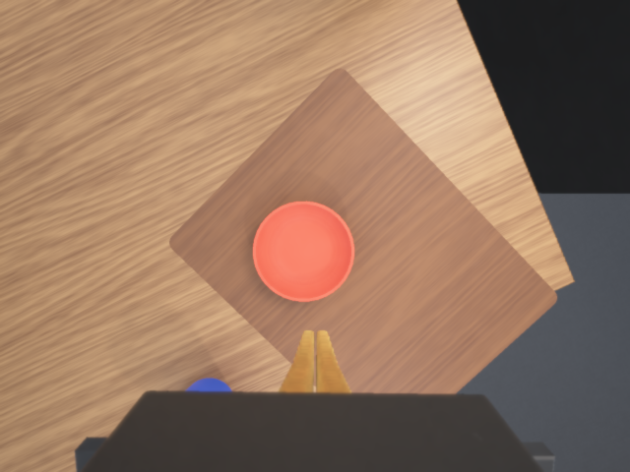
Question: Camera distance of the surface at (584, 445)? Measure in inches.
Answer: 52.3 in.

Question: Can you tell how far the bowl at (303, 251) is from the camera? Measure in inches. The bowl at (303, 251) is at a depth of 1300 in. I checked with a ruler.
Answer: About 17.3 in, going by the photo. Is 1300 in a typo?

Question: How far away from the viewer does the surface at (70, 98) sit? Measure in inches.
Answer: 16.7 in.

